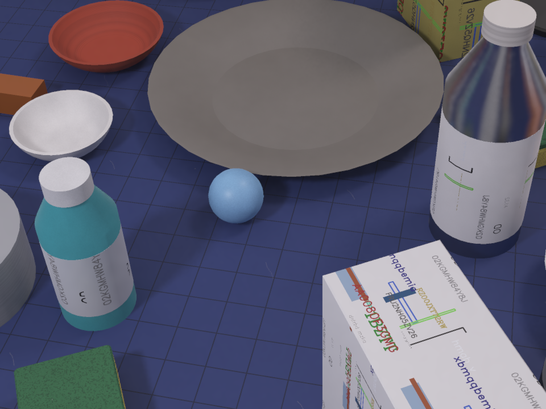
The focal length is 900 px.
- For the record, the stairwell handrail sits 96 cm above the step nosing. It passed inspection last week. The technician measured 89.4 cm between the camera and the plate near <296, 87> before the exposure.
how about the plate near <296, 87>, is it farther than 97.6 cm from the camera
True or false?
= false
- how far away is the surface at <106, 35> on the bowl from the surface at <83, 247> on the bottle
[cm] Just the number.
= 40.8
